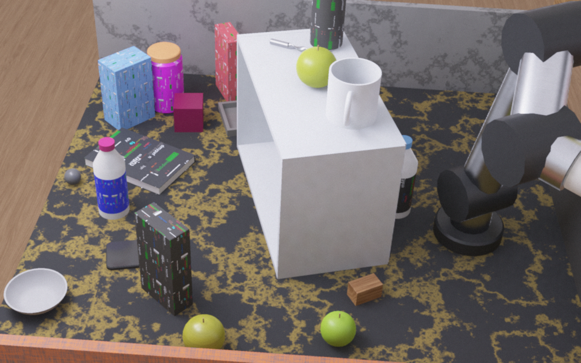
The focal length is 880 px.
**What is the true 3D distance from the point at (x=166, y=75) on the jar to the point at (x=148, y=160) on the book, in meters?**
Around 0.22 metres, point to point.

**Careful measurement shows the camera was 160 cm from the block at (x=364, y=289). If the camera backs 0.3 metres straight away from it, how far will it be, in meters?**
Going by the figure you gave, it's 1.9 metres.

